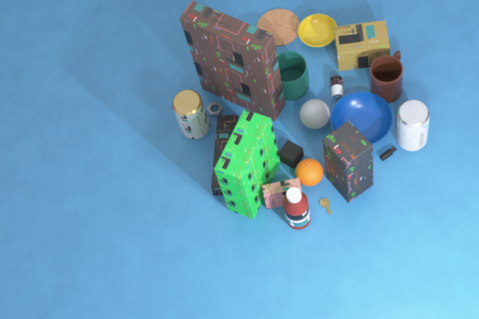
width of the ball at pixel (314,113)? About 0.06 meters.
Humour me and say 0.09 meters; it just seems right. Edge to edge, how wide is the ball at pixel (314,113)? About 0.06 meters.
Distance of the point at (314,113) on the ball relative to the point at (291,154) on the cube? About 0.1 meters.
